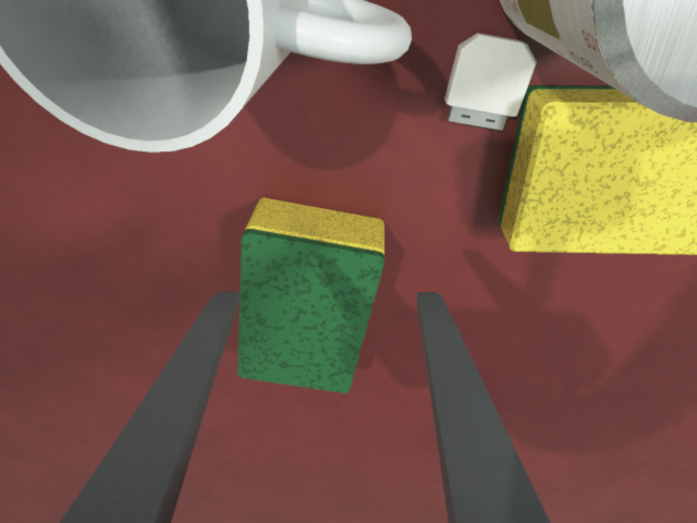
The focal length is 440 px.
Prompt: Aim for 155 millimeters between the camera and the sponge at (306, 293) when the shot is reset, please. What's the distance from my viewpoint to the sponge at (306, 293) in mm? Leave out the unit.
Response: 228

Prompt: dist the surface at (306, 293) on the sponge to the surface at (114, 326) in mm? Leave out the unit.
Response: 164

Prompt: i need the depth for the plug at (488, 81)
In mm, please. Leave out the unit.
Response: 189

